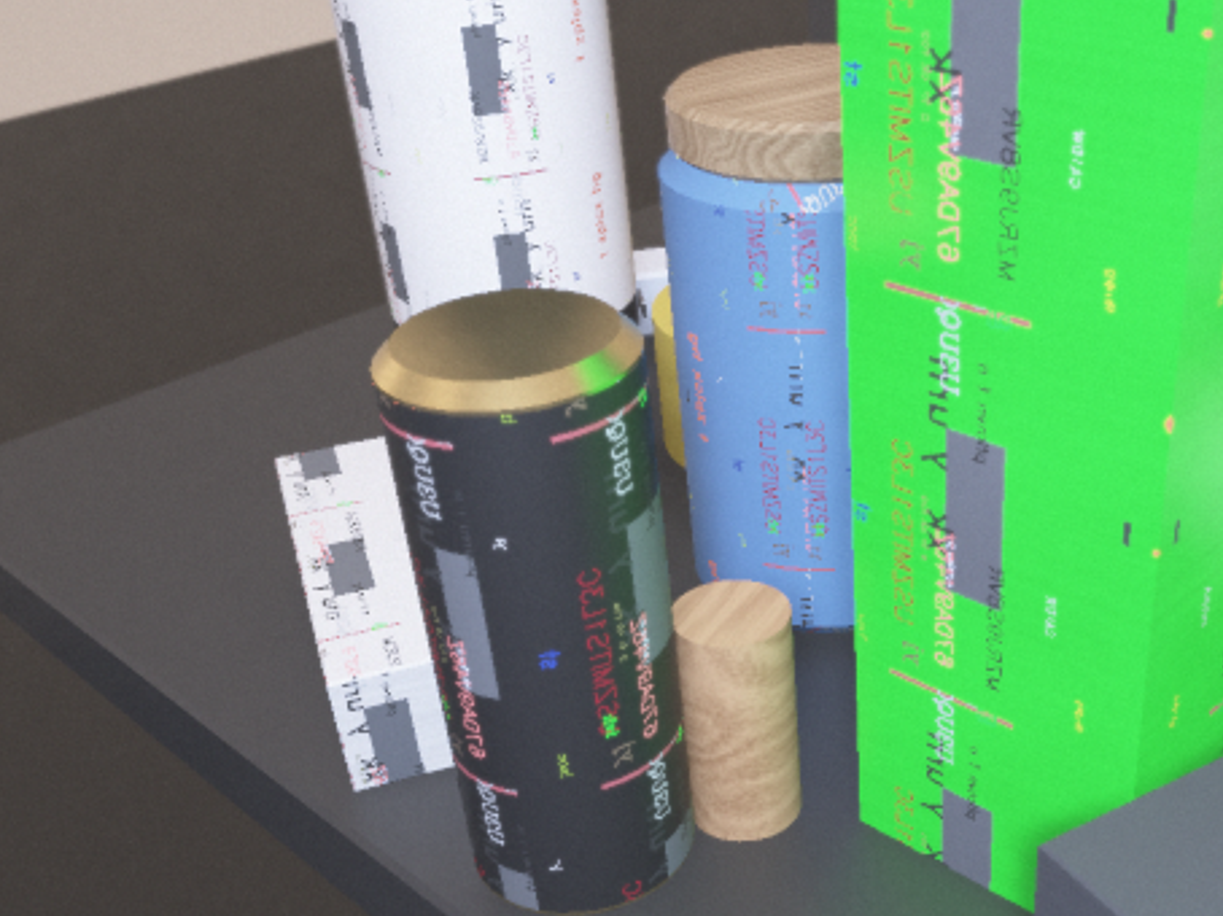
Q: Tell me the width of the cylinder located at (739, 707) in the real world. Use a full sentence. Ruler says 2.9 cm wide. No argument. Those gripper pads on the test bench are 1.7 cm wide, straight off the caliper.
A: The width across the cylinder located at (739, 707) works out to 2.9 cm.
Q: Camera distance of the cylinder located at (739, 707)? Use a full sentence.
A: The distance between the lens and the cylinder located at (739, 707) is 40.6 cm.
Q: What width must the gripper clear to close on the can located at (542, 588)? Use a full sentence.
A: The width of the can located at (542, 588) is 5.7 cm.
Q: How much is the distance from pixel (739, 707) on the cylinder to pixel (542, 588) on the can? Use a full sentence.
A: The direct distance between pixel (739, 707) on the cylinder and pixel (542, 588) on the can works out to 7.6 cm.
